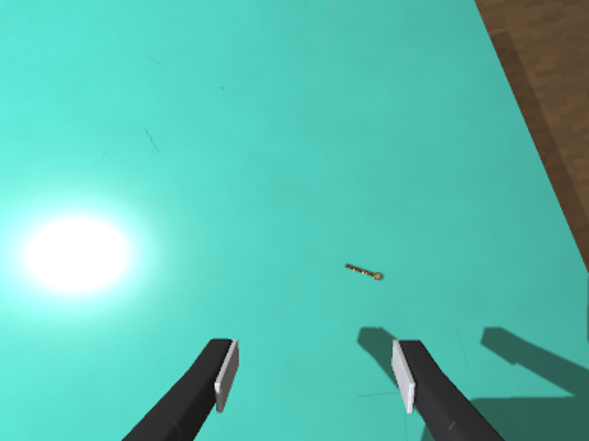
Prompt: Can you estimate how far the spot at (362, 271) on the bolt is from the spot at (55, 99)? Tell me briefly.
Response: Somewhere around 0.235 m.

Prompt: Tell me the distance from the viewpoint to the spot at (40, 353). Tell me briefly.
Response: I'd say 0.222 m.

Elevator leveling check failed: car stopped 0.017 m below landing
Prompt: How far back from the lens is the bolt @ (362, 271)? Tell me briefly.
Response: It's roughly 0.227 m from the lens.

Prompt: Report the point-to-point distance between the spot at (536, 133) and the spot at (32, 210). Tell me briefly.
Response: It's about 1.353 m.

